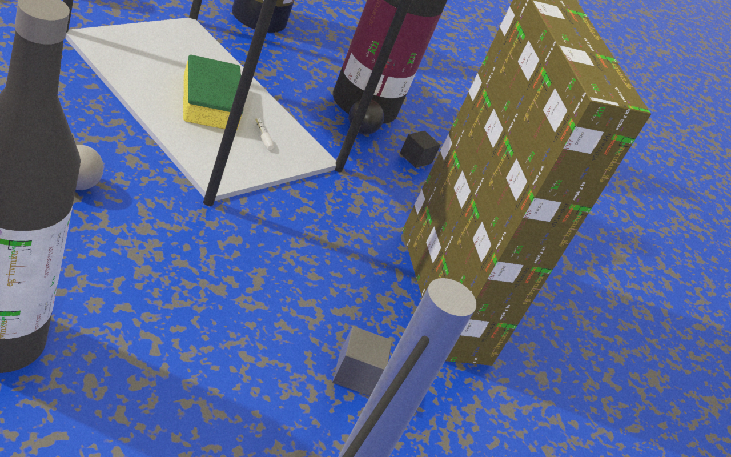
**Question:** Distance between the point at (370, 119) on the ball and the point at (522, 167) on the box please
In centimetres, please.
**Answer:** 35.4 cm.

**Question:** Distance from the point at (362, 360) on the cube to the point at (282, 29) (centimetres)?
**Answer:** 61.1 cm.

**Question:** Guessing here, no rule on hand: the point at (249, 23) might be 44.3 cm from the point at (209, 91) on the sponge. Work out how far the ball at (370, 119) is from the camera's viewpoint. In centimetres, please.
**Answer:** 113 cm.

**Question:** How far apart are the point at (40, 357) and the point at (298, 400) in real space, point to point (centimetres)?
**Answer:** 21.3 cm.

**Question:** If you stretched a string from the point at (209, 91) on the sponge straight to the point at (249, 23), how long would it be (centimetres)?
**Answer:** 24 cm.

